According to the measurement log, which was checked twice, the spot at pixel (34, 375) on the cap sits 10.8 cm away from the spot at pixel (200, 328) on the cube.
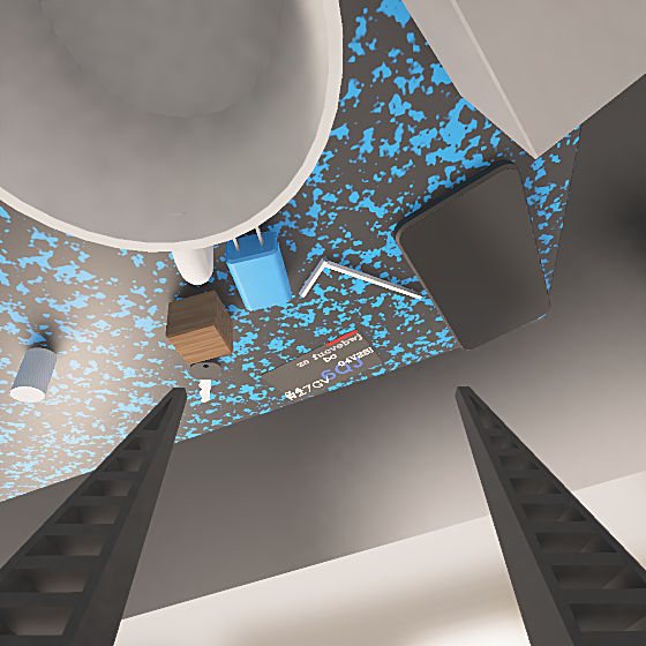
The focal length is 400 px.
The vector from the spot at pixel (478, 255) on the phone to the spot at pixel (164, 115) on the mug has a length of 18.8 cm.
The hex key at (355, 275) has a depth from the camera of 24.7 cm.
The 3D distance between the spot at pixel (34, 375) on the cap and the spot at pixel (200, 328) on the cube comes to 10.8 cm.
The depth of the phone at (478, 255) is 24.8 cm.
